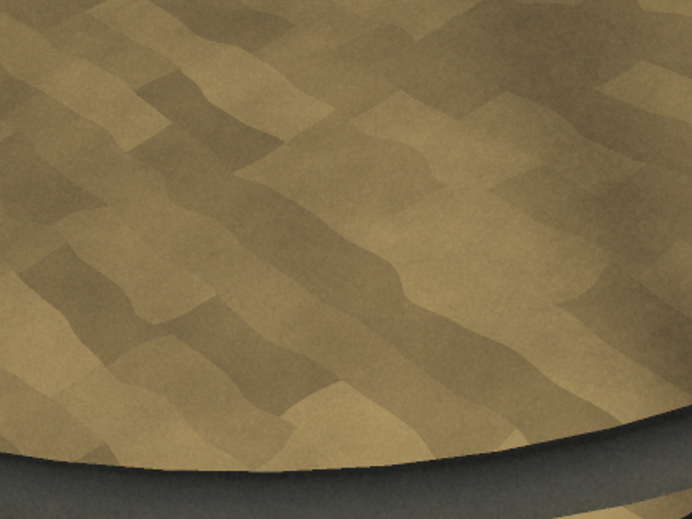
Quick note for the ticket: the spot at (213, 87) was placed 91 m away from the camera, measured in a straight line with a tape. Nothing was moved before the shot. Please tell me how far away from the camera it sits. It looks closer to 91.3 centimeters, so I'd double-check that 91 m.
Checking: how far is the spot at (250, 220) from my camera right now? 83.2 centimeters
